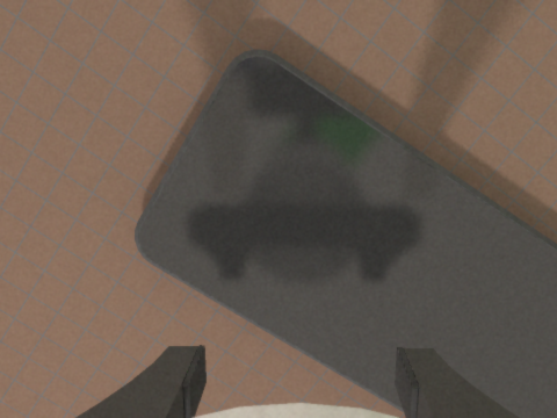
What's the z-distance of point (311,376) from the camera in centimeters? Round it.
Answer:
15 centimeters
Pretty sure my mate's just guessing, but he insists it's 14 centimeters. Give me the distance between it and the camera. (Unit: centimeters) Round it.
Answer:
15 centimeters
